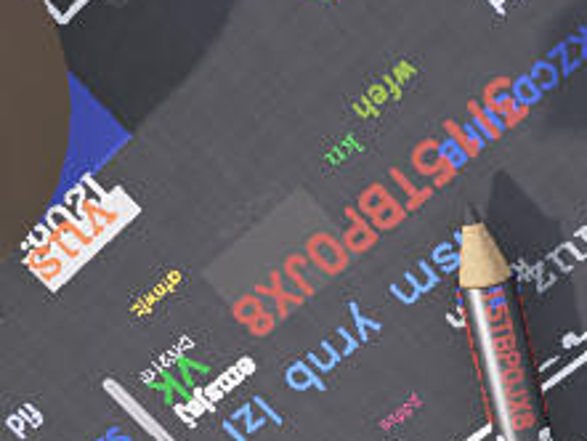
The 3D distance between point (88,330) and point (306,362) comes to 0.057m.
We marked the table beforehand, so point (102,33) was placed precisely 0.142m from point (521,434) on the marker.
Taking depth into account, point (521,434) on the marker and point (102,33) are 0.142m apart.
